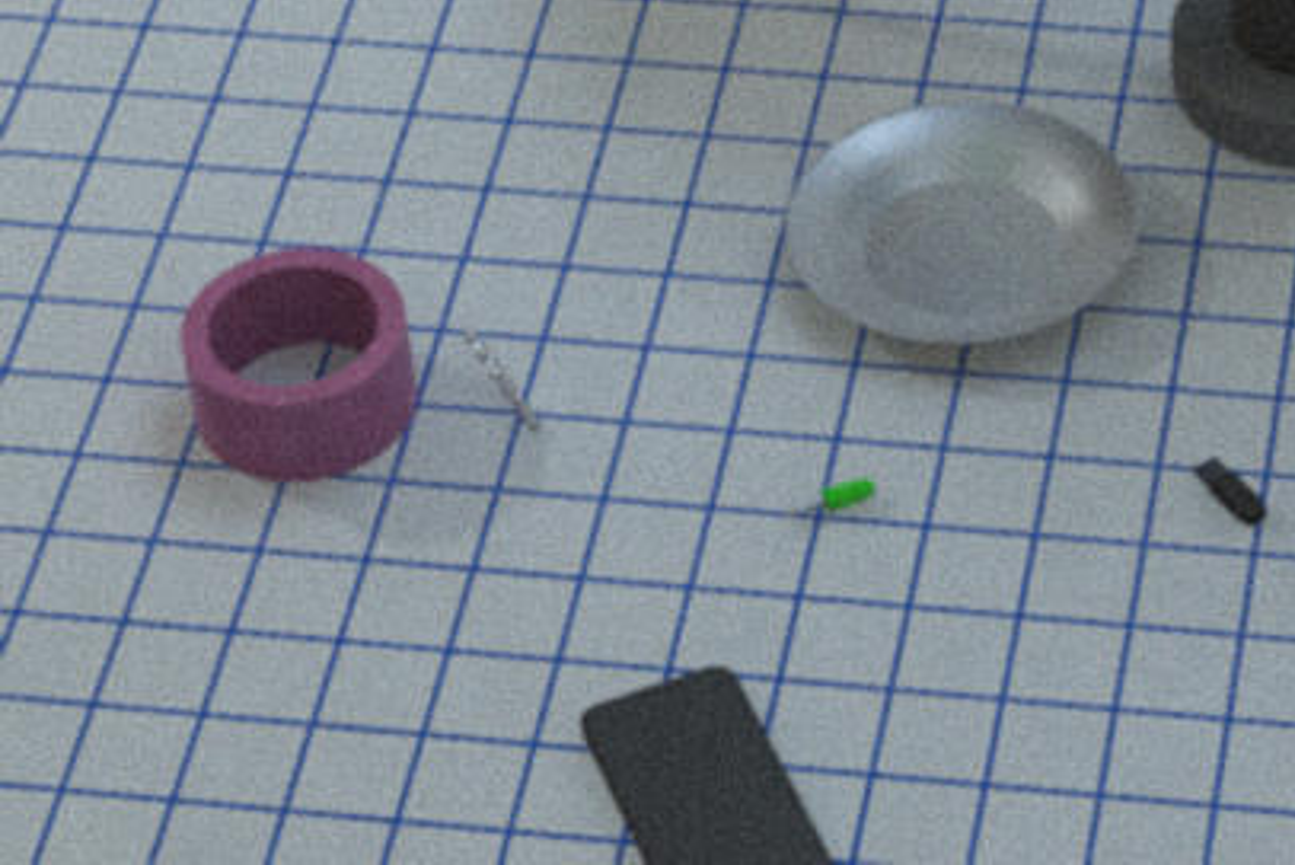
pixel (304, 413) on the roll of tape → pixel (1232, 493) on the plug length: 0.4 meters
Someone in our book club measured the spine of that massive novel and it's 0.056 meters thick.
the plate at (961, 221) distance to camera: 2.44 meters
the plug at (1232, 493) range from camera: 2.3 meters
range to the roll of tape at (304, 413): 2.31 meters
